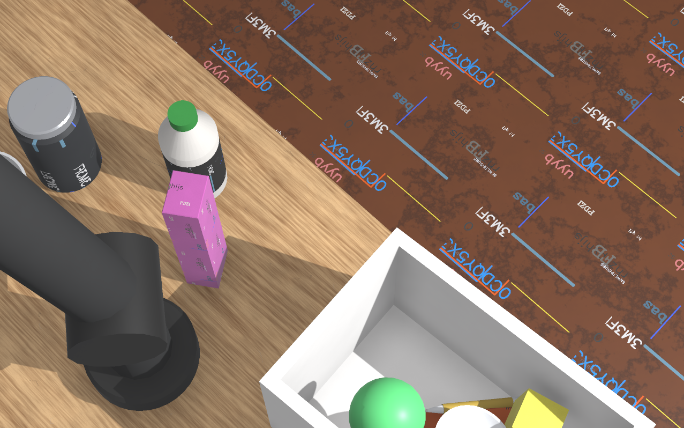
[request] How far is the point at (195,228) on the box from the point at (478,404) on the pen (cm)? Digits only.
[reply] 32.6
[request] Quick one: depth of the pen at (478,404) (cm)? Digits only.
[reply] 116.6
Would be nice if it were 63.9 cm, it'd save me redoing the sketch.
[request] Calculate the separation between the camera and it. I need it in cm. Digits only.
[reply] 116.6
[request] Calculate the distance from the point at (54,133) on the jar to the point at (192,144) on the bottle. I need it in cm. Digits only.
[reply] 14.3
